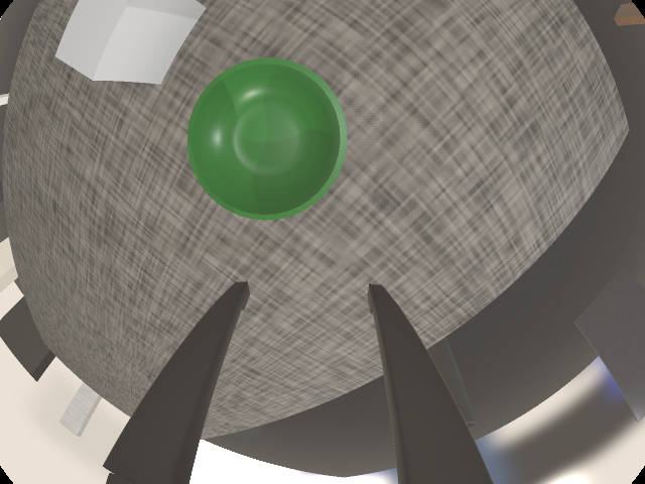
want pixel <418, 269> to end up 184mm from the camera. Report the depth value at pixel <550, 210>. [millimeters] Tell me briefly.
Pixel <550, 210> sits 129mm from the camera.
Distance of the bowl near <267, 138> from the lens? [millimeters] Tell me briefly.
The bowl near <267, 138> is at a depth of 121mm.
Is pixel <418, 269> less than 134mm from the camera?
no
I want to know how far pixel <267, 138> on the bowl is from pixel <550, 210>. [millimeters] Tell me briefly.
From pixel <267, 138> on the bowl to pixel <550, 210> it is 208mm.
